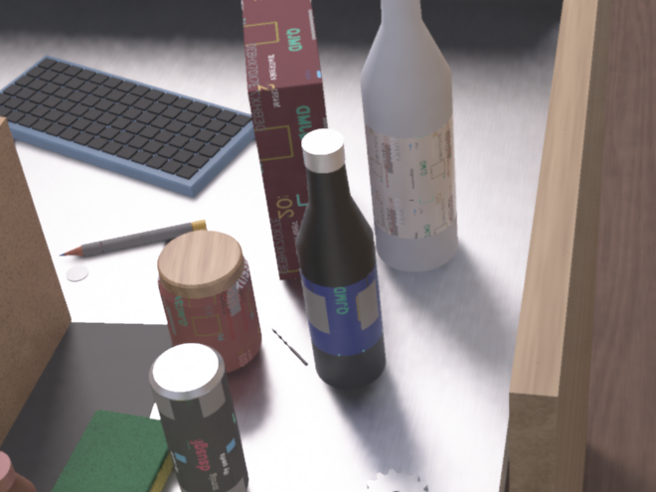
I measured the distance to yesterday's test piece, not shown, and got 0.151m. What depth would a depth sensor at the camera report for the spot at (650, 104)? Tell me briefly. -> 2.621m.
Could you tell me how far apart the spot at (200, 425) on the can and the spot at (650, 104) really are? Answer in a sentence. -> It's about 1.951m.
